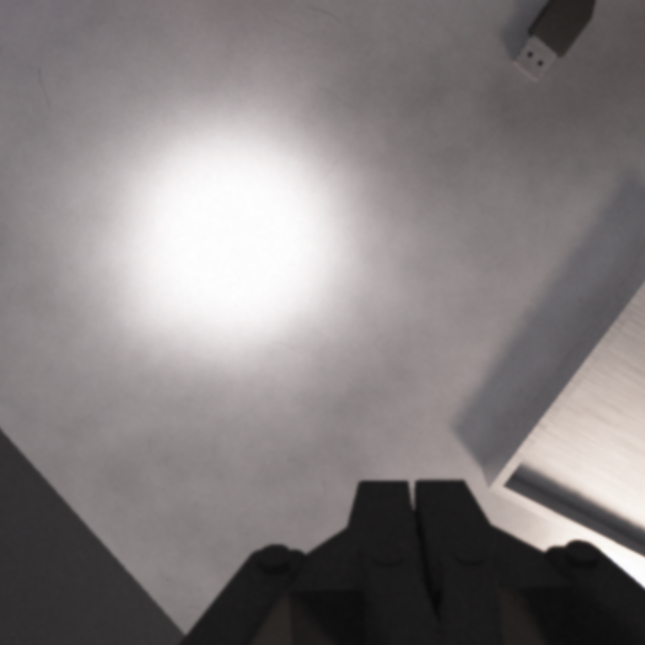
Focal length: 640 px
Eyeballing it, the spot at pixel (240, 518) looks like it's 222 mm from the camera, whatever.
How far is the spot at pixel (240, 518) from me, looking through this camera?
About 334 mm
